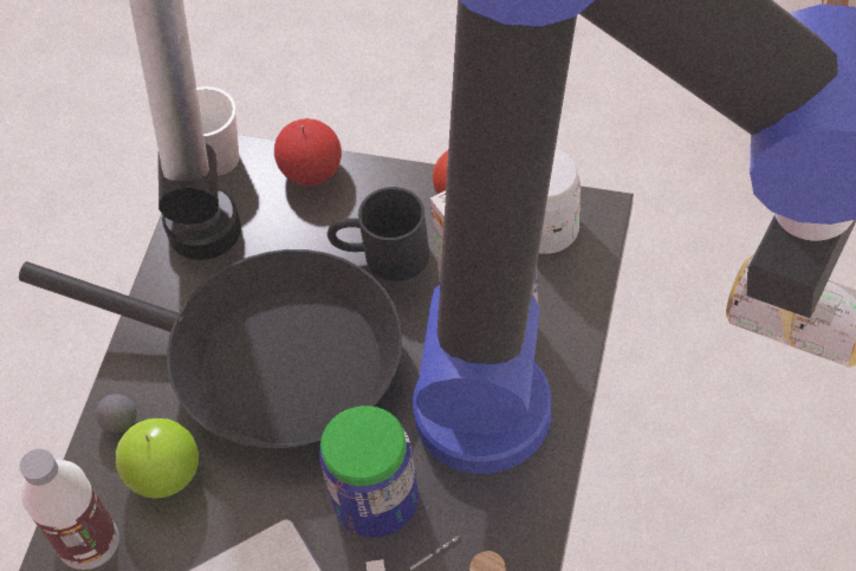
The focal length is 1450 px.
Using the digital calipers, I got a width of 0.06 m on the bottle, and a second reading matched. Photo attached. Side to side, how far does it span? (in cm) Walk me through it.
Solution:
Physical span ≈ 6.0 cm (as stated)
Answer: 6.0 cm
